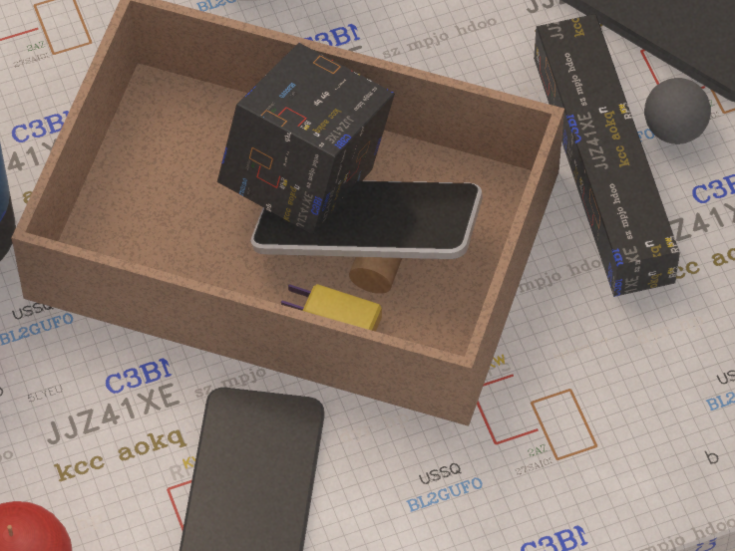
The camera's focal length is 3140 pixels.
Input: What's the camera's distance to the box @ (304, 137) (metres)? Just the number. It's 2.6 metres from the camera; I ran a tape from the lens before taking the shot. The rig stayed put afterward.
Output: 2.6
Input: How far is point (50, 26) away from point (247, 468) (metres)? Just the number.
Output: 0.49
